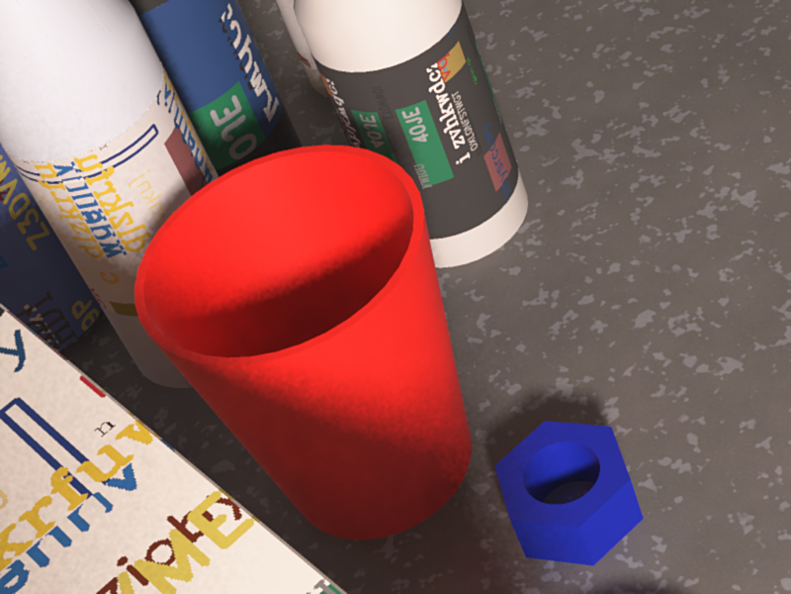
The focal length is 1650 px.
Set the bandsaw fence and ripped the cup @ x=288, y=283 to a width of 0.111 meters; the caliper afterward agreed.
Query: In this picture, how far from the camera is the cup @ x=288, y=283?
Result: about 0.741 meters
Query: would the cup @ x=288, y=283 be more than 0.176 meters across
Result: no
